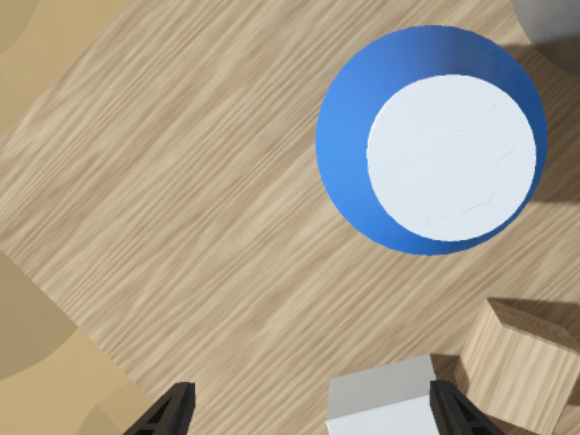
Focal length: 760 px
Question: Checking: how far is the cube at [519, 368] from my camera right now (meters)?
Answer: 0.25 m

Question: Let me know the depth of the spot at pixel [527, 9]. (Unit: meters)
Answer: 0.24 m

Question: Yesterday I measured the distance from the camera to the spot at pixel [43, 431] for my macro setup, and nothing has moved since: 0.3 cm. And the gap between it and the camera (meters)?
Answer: 0.3 cm can't be right. It looks like about 0.3 m.

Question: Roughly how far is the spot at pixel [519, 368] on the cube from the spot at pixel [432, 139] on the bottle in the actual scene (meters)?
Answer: 0.14 m

